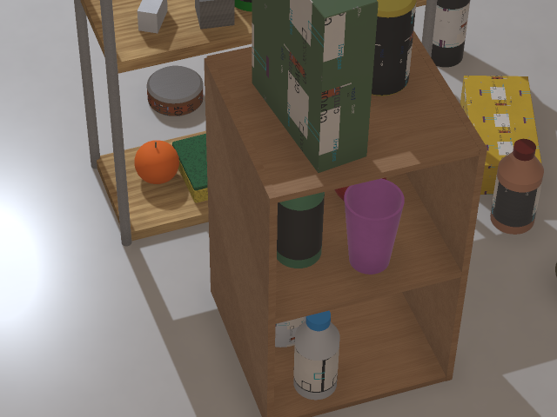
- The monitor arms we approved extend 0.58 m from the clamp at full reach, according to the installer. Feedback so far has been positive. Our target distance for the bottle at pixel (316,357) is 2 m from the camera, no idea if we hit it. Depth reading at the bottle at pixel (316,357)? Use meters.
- 1.89 m
